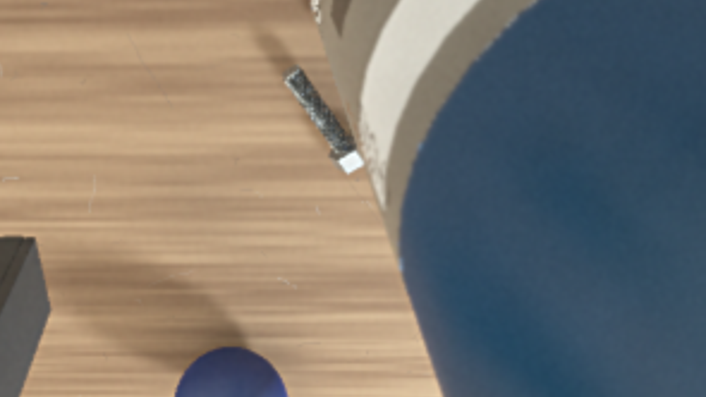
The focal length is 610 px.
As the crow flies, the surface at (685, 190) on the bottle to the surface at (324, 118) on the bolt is 0.14 metres.
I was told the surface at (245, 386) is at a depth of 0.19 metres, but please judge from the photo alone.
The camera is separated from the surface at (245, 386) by 0.2 metres.
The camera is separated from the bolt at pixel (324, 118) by 0.17 metres.
